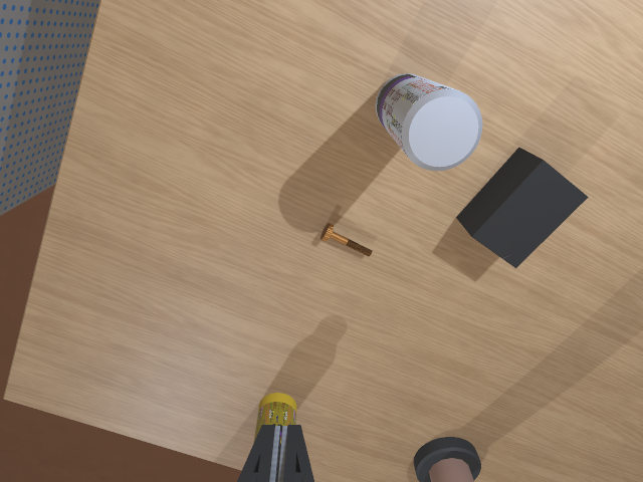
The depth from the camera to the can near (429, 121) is 27.3 cm.
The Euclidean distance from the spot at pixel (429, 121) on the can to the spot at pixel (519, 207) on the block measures 16.9 cm.
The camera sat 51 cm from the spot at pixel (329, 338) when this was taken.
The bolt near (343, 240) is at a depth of 44 cm.
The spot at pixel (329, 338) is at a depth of 51 cm.
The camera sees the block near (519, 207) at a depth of 39 cm.
